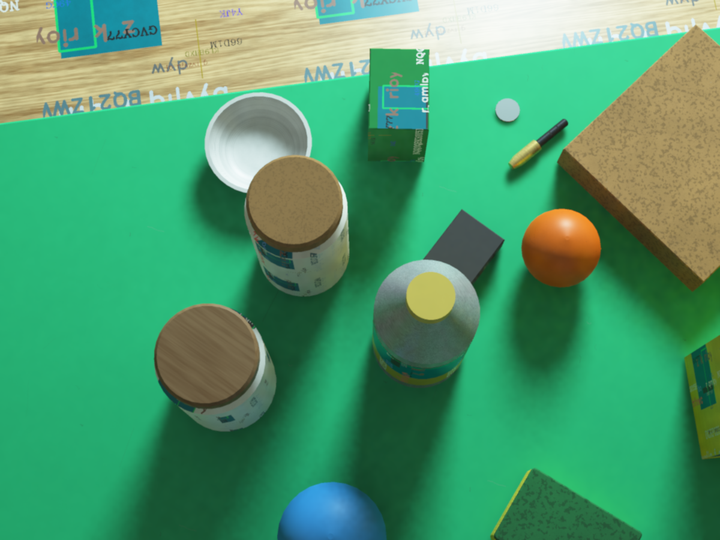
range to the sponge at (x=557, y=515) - 0.835 m
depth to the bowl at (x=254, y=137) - 0.927 m
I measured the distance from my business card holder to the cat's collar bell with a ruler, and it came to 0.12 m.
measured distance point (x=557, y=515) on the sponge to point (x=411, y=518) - 0.103 m
